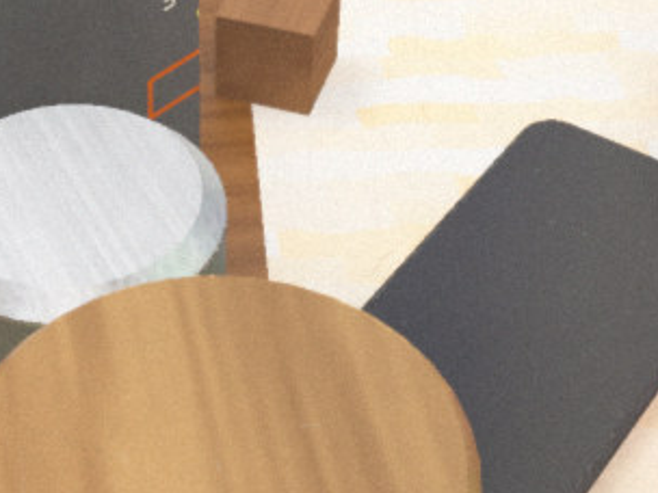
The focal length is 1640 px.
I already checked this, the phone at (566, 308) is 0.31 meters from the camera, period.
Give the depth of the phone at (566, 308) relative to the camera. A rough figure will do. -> 0.31 meters from the camera.
